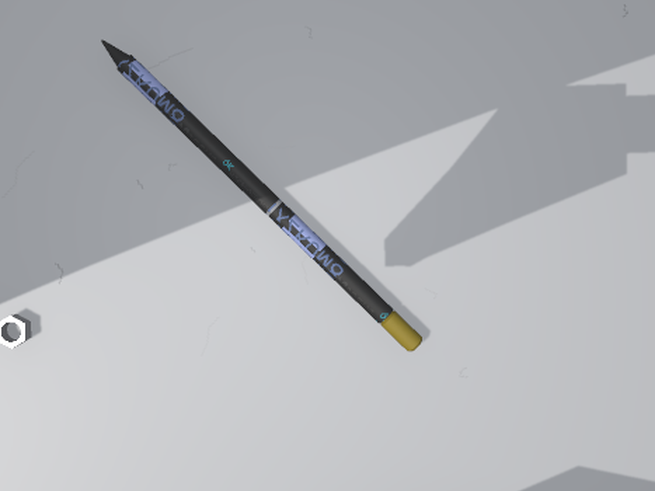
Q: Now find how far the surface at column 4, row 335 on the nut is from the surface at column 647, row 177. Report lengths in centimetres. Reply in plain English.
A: Around 22.8 cm, point to point.
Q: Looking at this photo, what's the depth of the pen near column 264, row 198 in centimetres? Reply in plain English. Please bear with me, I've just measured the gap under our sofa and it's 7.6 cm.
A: I'd estimate 22.4 cm.
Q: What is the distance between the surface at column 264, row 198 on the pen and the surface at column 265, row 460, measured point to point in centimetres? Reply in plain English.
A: About 9.1 cm.
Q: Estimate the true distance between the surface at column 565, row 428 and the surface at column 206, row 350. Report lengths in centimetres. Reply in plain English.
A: Looks like 12.9 cm.
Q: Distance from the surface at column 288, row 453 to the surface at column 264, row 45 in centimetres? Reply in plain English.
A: Around 14.1 cm, point to point.
